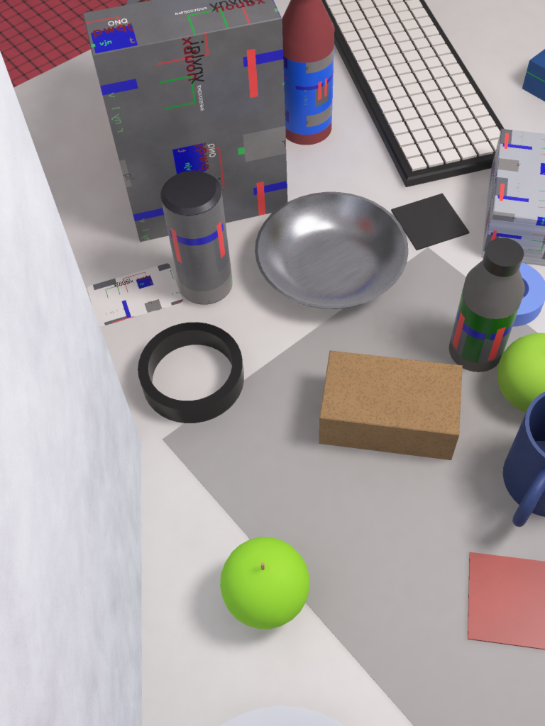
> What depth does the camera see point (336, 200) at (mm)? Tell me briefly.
Roughly 855 millimeters.
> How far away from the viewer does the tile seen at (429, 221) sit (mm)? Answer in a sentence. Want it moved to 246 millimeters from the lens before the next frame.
The tile seen at (429, 221) sits about 866 millimeters away.
